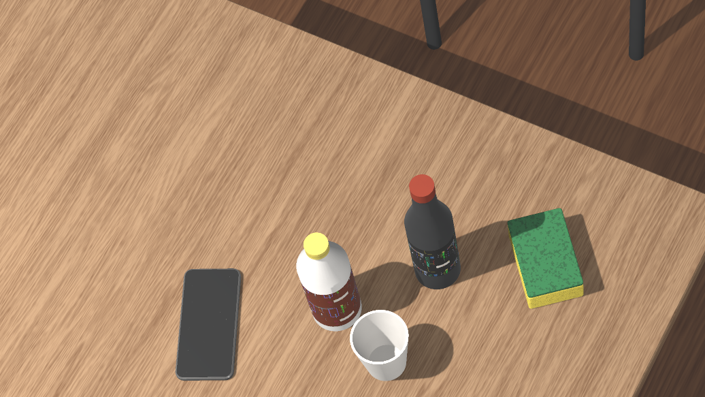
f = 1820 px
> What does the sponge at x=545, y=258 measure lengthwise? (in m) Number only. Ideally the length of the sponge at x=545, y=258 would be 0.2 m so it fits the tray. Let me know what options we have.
0.12
